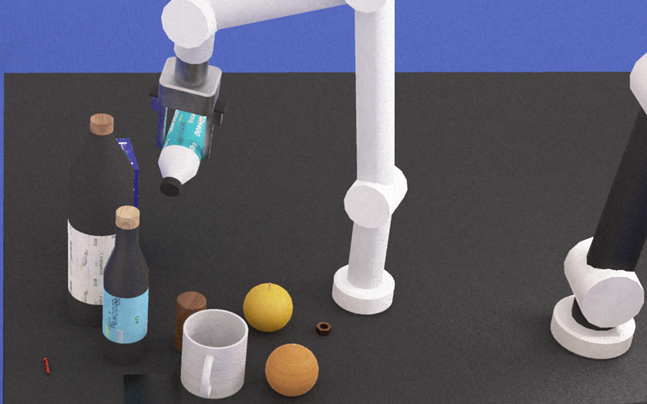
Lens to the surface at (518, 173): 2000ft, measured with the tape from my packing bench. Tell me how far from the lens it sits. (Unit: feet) About 8.1ft, going by the photo. Is 2000ft a typo?
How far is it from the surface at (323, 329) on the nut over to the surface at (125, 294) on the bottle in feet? 1ft
